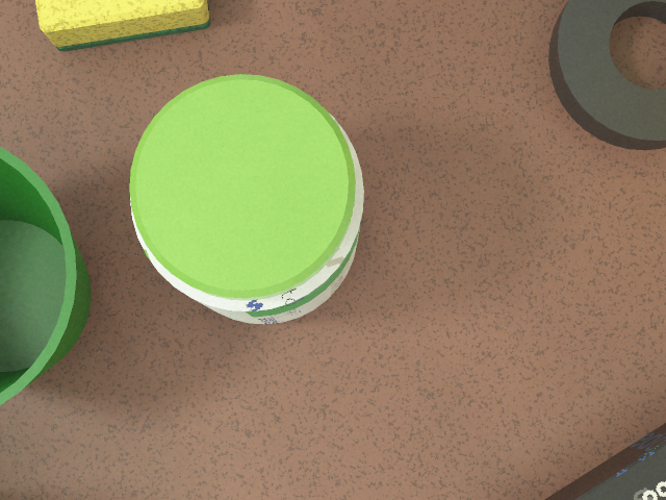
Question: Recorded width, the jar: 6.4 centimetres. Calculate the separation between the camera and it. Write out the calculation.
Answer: True size ~ 6.4 cm, as given
Opposite edges: (131, 170), (360, 223)
Size in pixels = sqrt((360 - 131)**2 + (223 - 170)**2) = 235 px
Focal length ~ 1260 px
Depth = focal length * true size / size in pixels = 1260 * 6.4 / 235 = 34.3 cm
